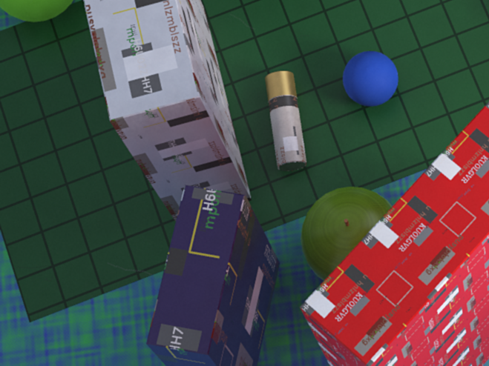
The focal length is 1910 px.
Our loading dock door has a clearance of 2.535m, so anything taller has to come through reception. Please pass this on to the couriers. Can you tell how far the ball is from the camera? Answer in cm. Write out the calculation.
Real size ~ 3.9 cm
Endpoints: (350, 59), (389, 98)
Size in the image = sqrt((389 - 350)**2 + (98 - 59)**2) = 55 px
Distance = focal length * real size / size in the image = 1910 * 3.9 / 55 = 135.4 cm
